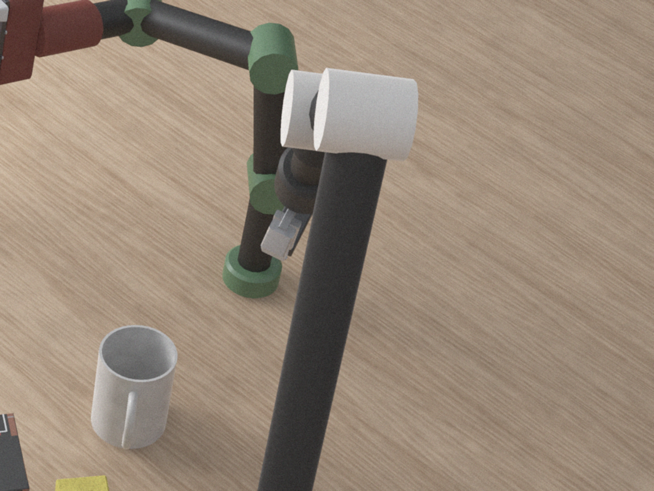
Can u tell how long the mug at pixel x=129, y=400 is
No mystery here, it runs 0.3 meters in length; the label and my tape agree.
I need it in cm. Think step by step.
True size = 30.0 cm (as stated)
No estimate is needed, so the answer is 30.0 cm.
